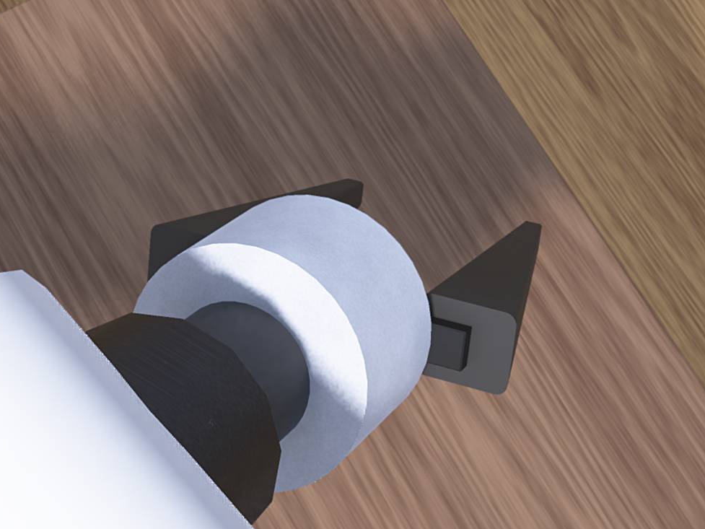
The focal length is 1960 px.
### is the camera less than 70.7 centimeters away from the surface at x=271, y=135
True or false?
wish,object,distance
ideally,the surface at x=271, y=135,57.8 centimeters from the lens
false

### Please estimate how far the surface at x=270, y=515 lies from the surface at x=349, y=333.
about 33.6 centimeters

